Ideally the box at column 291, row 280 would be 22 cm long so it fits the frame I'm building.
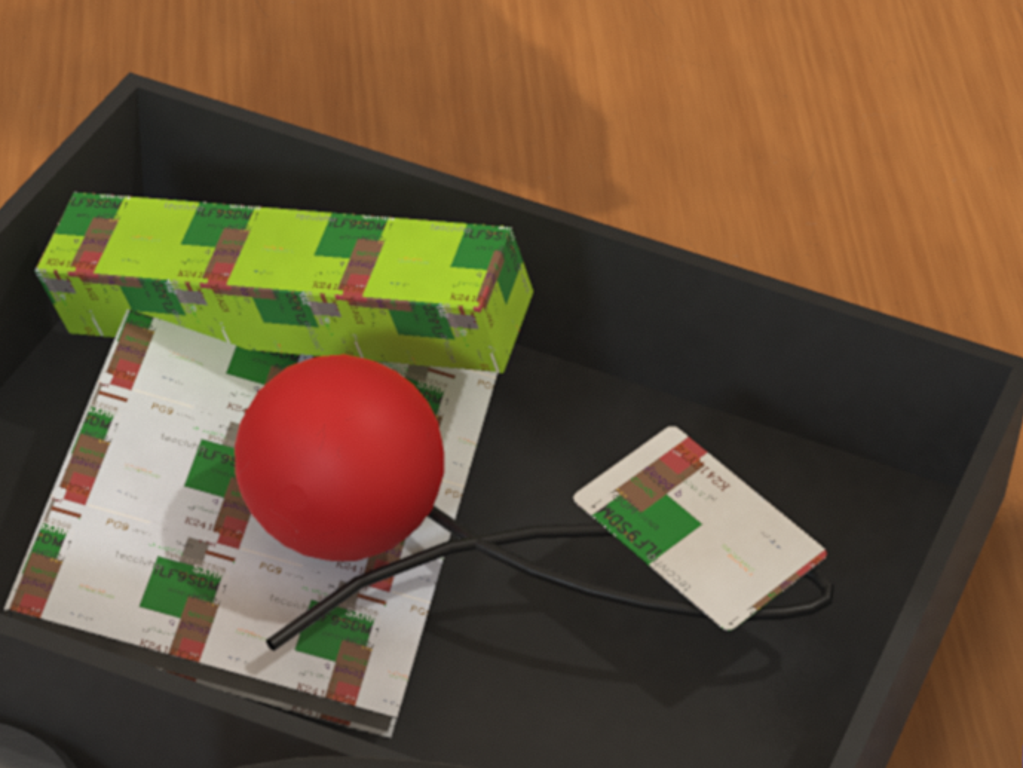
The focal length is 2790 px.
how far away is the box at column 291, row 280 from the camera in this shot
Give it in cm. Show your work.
Physical size ≈ 19.0 cm
Edges: (41, 258), (528, 302)
Size in the image = sqrt((528 - 41)^2 + (302 - 258)^2) = 489 px
Depth = focal length * physical size / size in the image = 2790 * 19.0 / 489 = 108.4 cm
